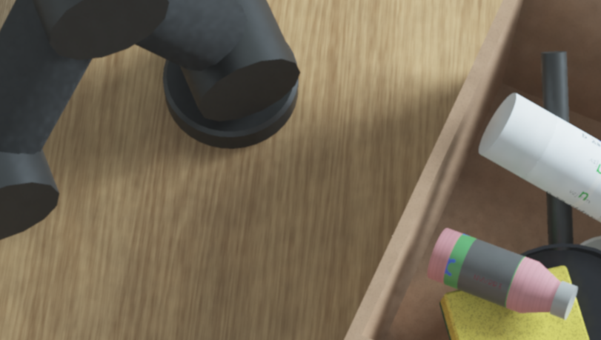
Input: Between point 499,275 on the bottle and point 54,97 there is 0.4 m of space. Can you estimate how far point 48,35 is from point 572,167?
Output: 0.44 m
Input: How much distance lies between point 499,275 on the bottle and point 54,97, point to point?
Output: 0.4 m
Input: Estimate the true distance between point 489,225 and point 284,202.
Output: 0.2 m
